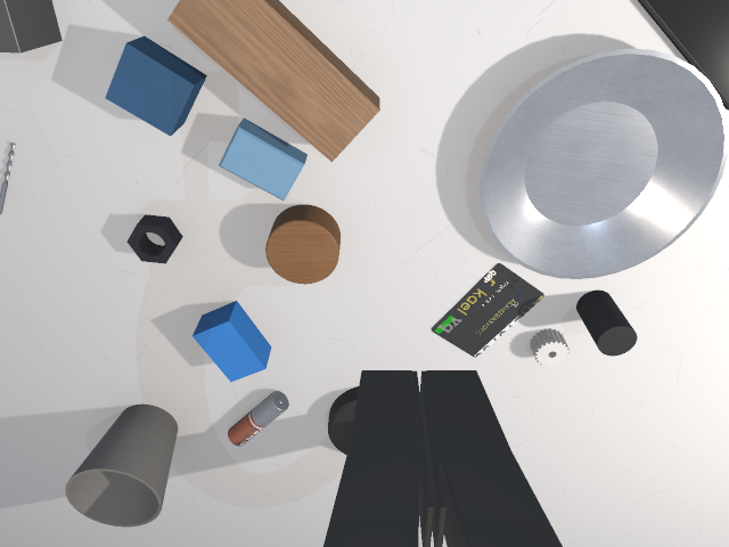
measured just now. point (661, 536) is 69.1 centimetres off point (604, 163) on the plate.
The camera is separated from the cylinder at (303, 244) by 52.6 centimetres.
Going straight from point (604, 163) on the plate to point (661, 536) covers 69.1 centimetres.
